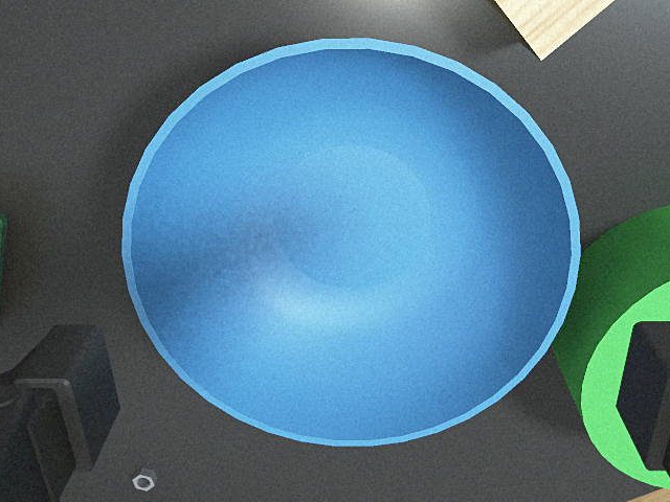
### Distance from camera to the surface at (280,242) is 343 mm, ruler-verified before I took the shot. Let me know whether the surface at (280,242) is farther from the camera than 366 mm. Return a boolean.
false

